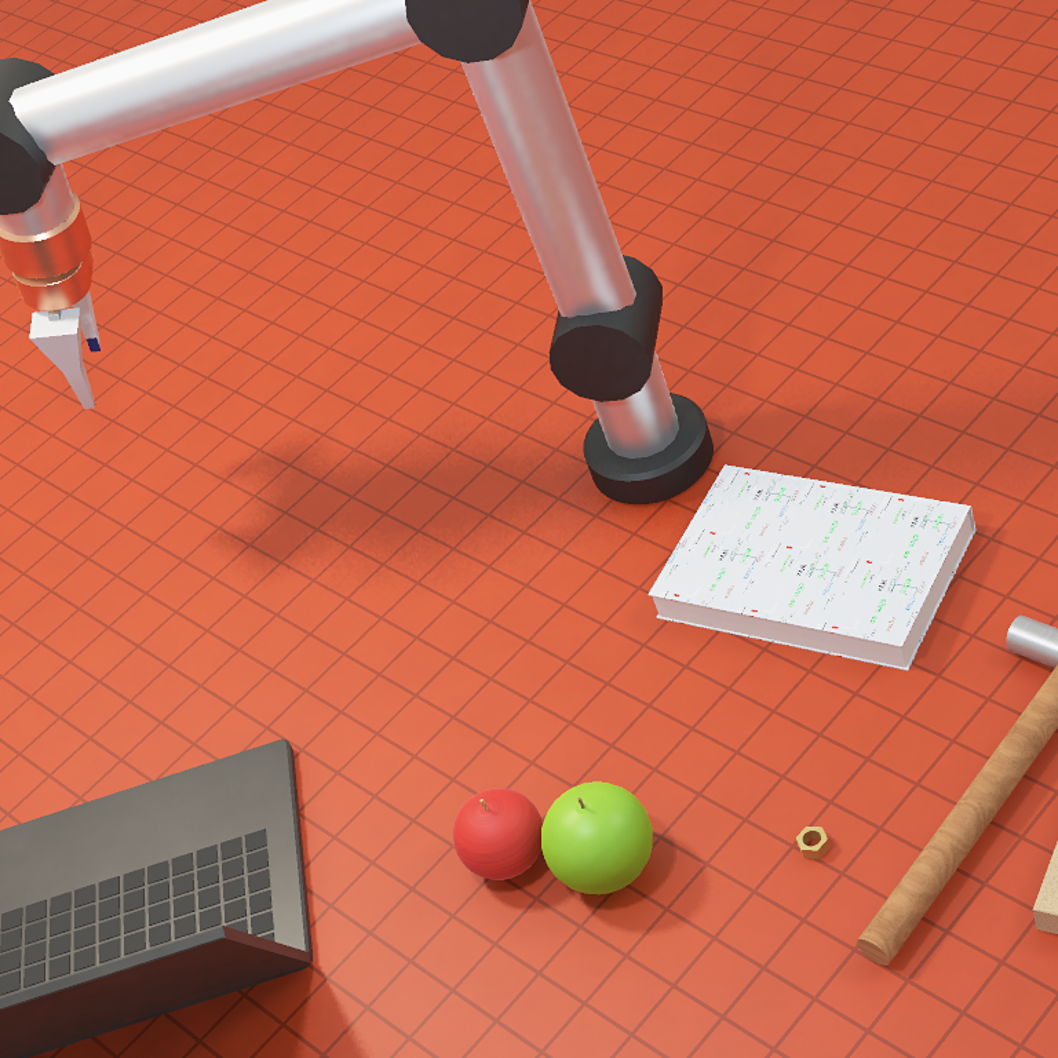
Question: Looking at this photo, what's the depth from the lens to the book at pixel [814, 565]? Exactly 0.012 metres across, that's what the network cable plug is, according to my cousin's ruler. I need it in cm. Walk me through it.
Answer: Real span ~ 21.0 cm
Opposite edges: (684, 535), (946, 590)
Apparent span = sqrt((946 - 684)**2 + (590 - 535)**2) = 268 px
Focal length ~ 2080 px
Depth = focal length * real span / apparent span = 2080 * 21.0 / 268 = 163.0 cm
